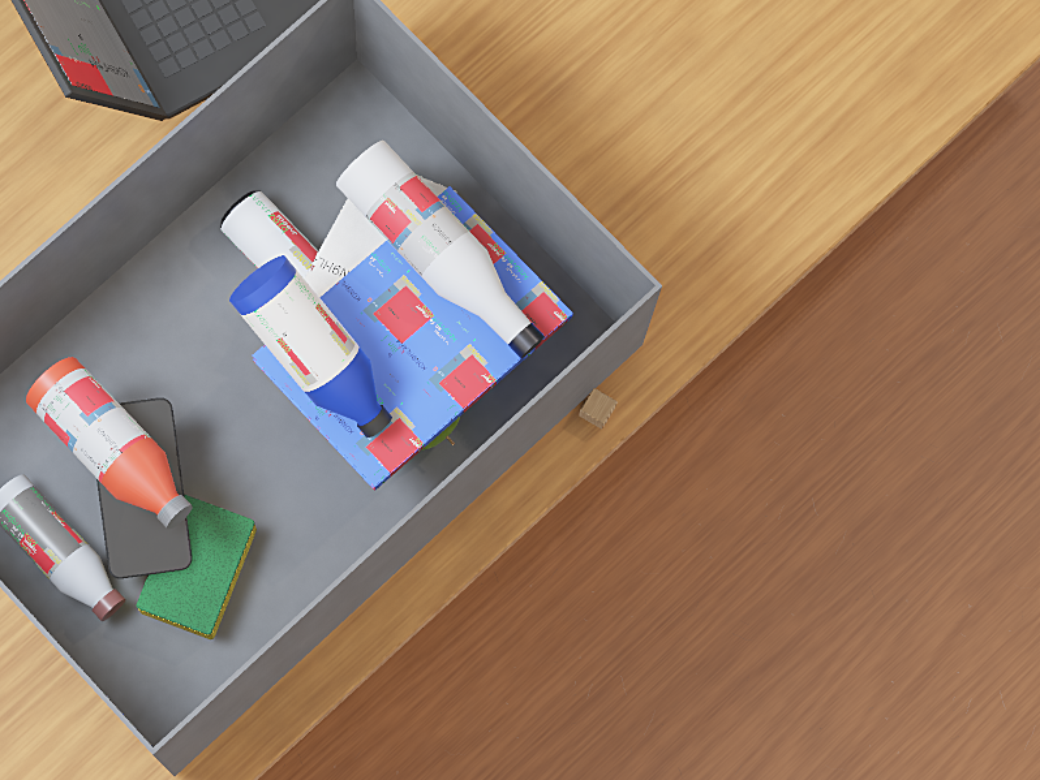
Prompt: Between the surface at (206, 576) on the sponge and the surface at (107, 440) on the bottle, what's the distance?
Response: 0.6ft

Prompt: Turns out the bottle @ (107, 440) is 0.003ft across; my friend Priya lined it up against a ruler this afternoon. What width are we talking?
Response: That 0.003ft doesn't fit this picture. I'd estimate 0.2ft.

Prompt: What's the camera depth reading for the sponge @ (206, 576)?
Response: 8.5ft

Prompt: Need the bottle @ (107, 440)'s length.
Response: 0.6ft

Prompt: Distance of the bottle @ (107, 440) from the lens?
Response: 8.2ft

